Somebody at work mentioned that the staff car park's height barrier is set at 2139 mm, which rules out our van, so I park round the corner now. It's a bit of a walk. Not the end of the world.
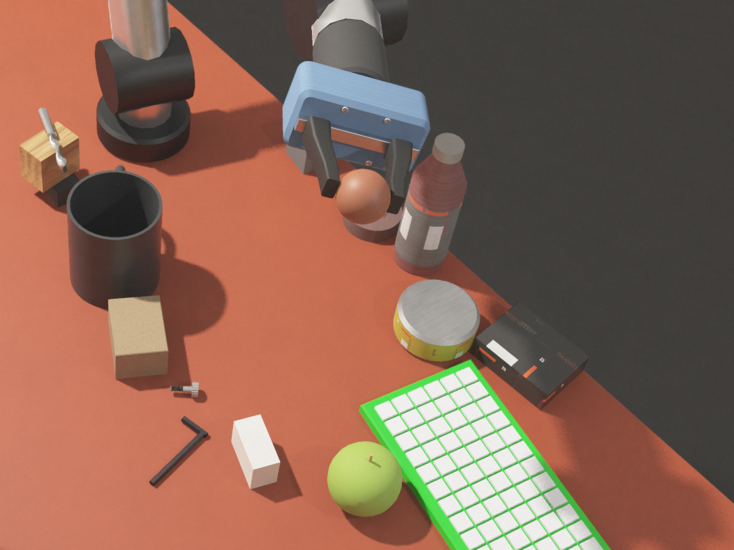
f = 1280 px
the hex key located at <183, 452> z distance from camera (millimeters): 1177
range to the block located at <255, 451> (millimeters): 1155
